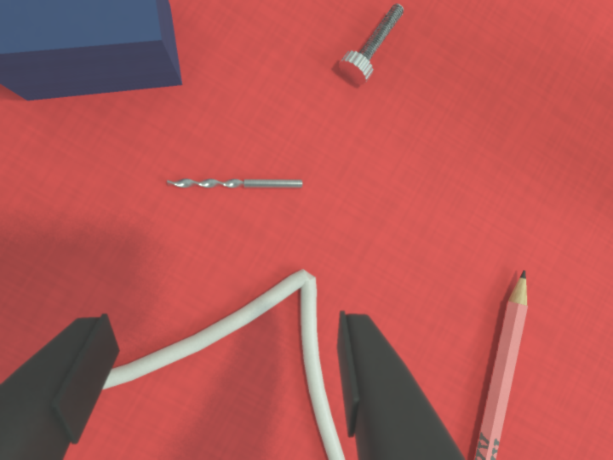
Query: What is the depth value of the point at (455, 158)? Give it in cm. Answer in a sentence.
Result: The distance from the camera to the point at (455, 158) is 18.4cm.
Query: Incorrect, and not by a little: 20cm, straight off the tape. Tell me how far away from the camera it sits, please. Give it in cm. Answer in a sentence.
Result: The point at (455, 158) is at a depth of 20cm.
